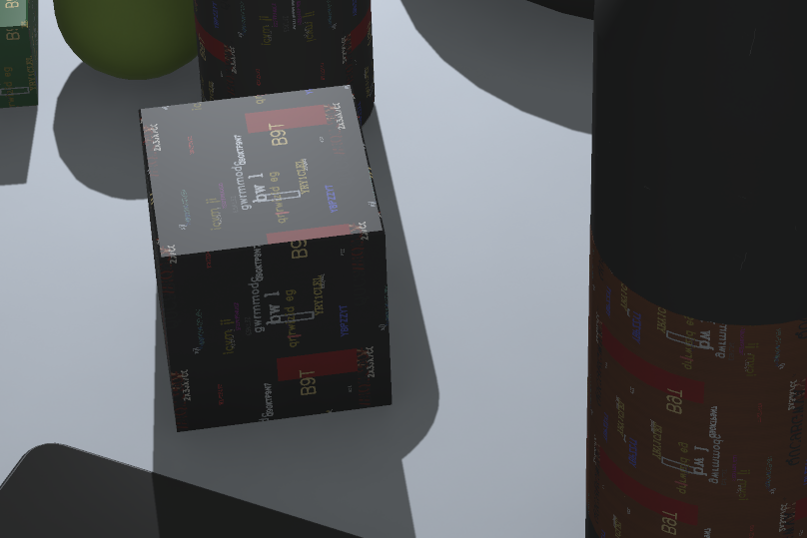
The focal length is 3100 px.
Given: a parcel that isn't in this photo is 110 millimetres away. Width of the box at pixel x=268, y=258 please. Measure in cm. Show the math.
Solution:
Depth ≈ 101.5 cm
Opposite edges: (155, 271), (385, 244)
Apparent size = √((385 - 155)² + (271 - 244)²) = 232 px
True size = depth · apparent size / focal length = 101.5 · 232 / 3100 = 7.6 cm
